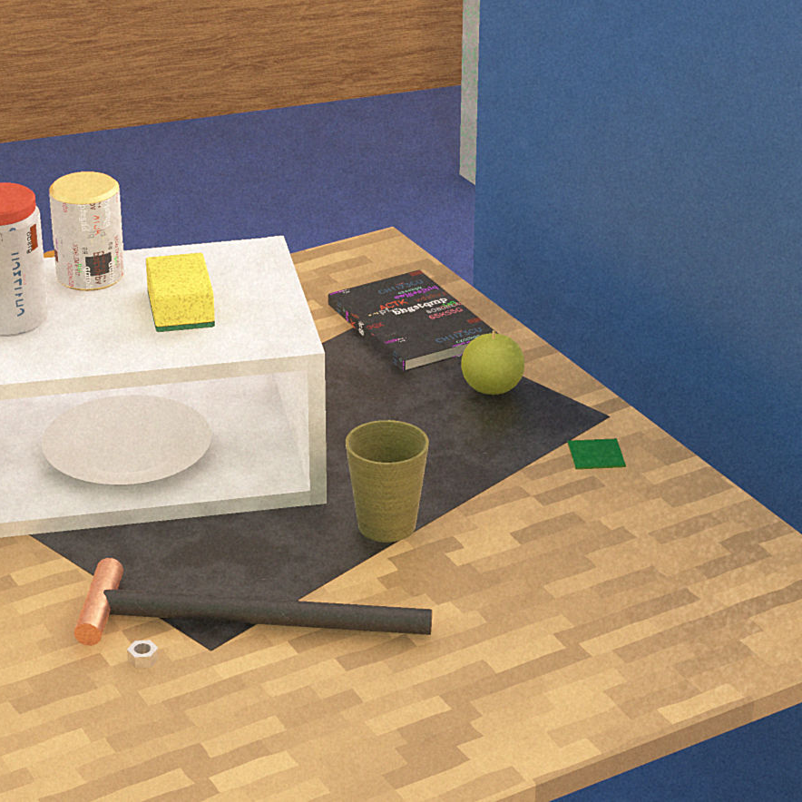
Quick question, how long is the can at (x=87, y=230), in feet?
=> 0.4
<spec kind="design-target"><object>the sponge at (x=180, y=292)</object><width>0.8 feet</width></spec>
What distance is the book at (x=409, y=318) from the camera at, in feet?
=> 8.7
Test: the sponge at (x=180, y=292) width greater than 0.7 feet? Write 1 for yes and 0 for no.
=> 0
